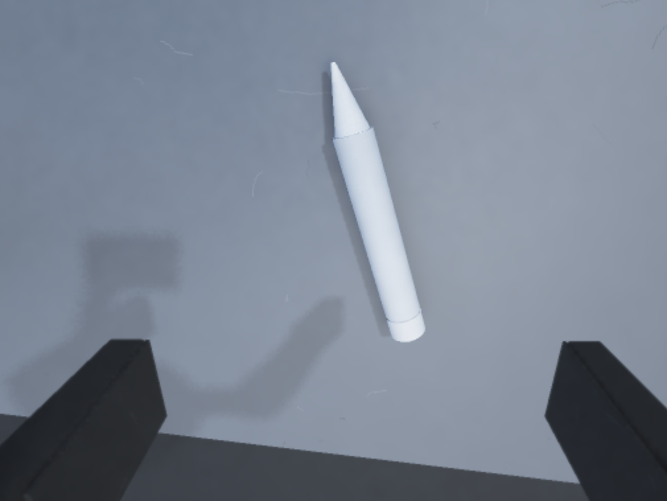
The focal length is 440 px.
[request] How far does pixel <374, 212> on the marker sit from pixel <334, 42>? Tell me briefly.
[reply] About 6.9 centimeters apart.
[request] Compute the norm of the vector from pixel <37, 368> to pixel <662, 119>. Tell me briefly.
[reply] Approximately 33.8 centimeters.
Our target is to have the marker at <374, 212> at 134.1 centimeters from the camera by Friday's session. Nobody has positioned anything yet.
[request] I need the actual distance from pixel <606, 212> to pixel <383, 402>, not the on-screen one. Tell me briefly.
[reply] 15.4 centimeters or so.
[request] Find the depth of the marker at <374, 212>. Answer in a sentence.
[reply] It's about 18.8 centimeters away.
